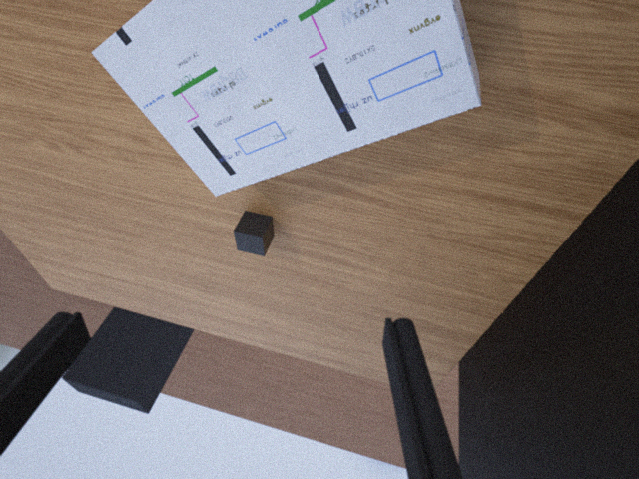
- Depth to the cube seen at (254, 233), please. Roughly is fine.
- 38 cm
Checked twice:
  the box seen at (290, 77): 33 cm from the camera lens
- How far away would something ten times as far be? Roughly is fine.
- 330 cm
